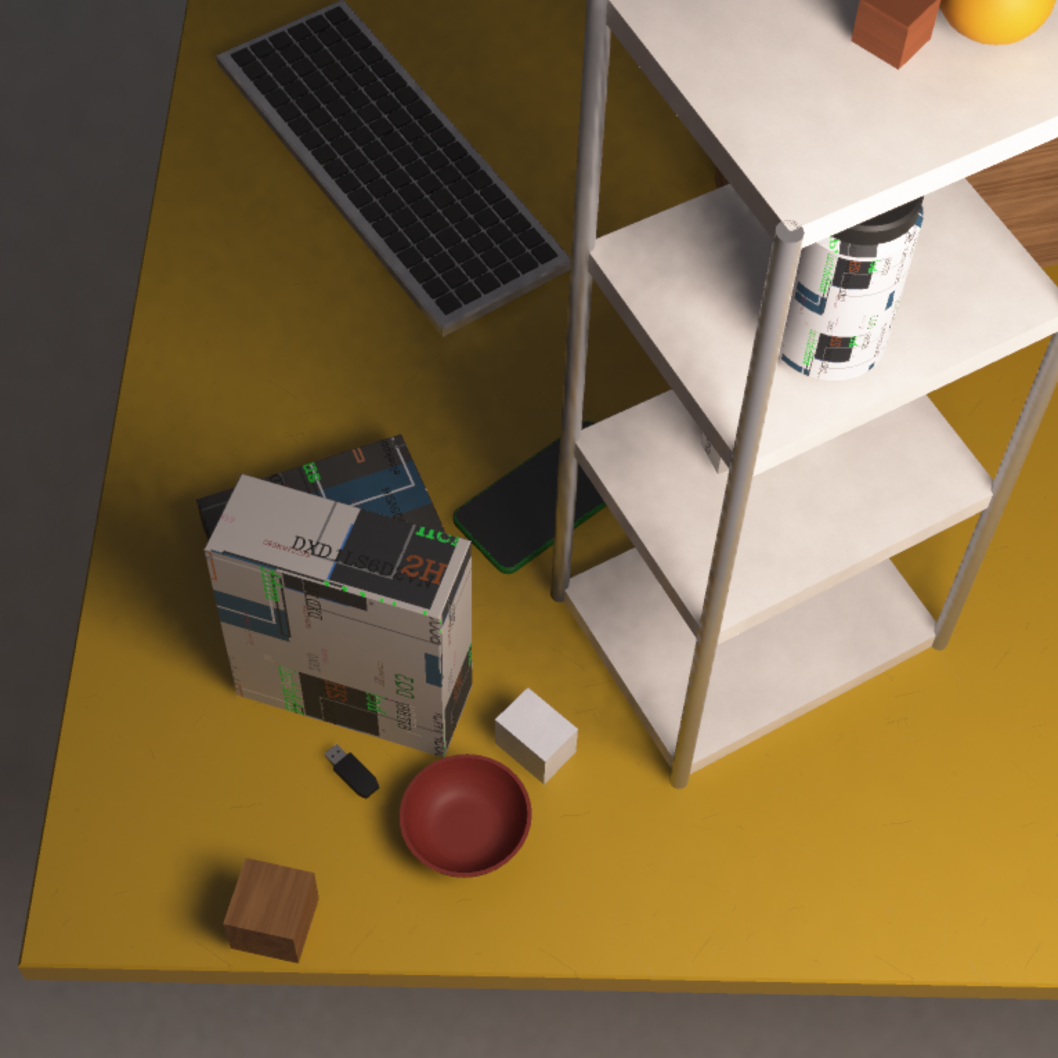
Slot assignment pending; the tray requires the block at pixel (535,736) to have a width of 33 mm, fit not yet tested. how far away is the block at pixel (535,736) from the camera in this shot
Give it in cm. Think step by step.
Physical size ≈ 5.6 cm
Edge pixels: (505, 710), (565, 761)
Size in the image = sqrt((565 - 505)^2 + (761 - 710)^2) = 79 px
Focal length ≈ 2010 px
Depth = focal length * physical size / size in the image = 2010 * 5.6 / 79 = 142.5 cm
